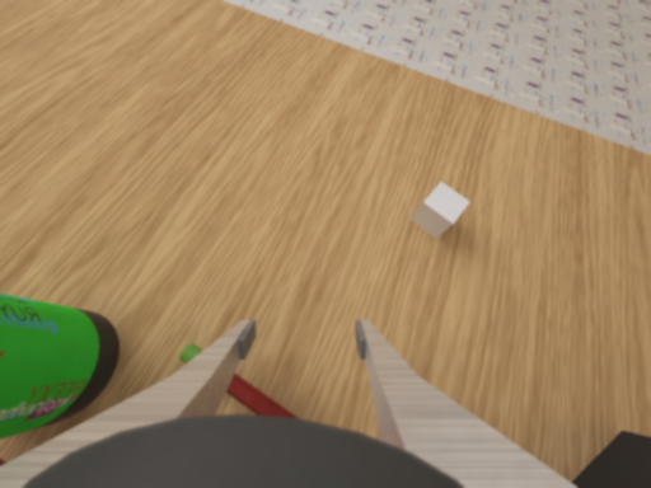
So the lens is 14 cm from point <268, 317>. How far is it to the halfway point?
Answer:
7 cm
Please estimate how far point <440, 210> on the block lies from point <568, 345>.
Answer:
10.7 cm
